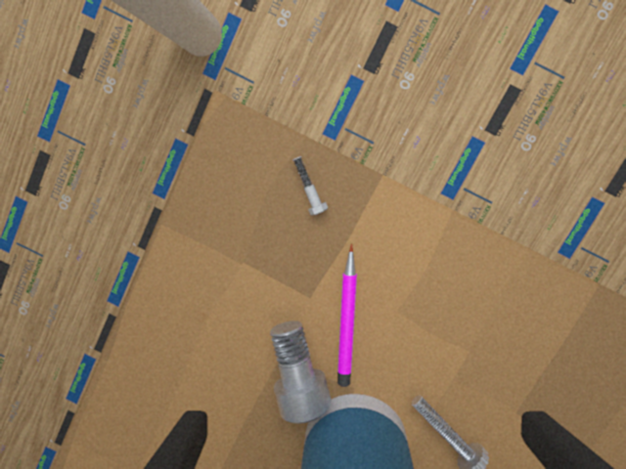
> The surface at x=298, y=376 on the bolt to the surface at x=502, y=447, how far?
Around 13.9 centimetres, point to point.
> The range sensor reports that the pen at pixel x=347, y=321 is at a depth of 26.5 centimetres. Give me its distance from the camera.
That's 26.5 centimetres.
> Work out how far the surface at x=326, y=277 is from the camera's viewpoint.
The depth is 27 centimetres.
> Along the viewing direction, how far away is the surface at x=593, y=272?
That's 97.9 centimetres.
